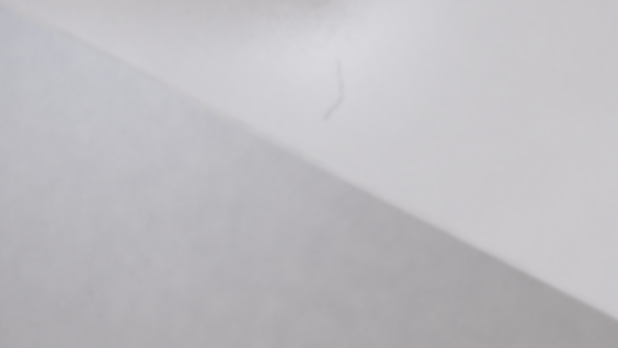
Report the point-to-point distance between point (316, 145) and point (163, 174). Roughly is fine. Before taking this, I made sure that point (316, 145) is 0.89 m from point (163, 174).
0.89 m
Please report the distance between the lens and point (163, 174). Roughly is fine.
1.1 m
